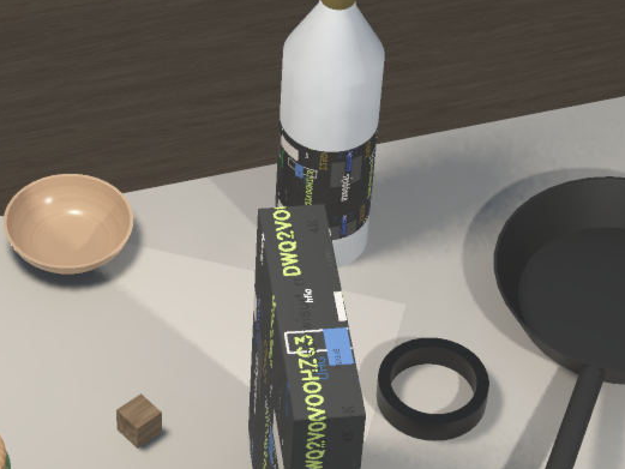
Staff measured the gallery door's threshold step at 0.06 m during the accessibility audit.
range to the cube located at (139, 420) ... 2 m
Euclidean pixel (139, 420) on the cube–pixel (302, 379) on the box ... 0.3 m
